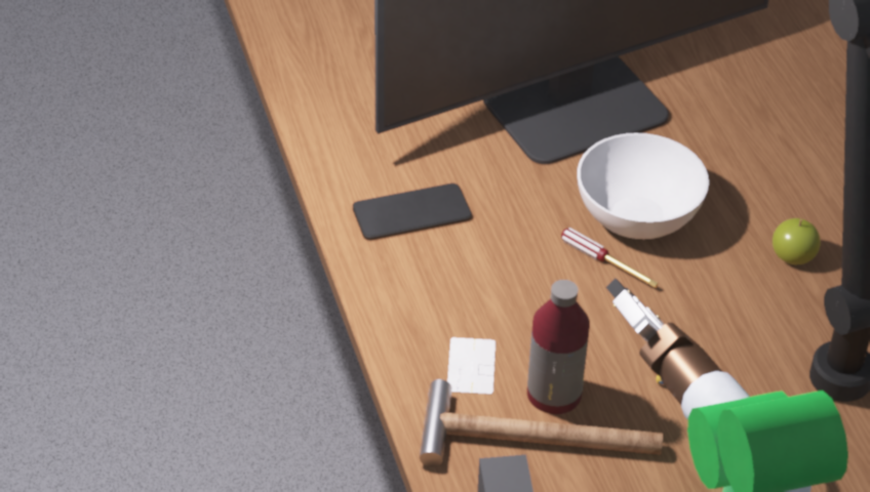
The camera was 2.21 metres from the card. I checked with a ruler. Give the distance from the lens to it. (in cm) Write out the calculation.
Distance from the camera ≈ 221.0 cm (given)
No estimate is needed, so the answer is 221.0 cm.
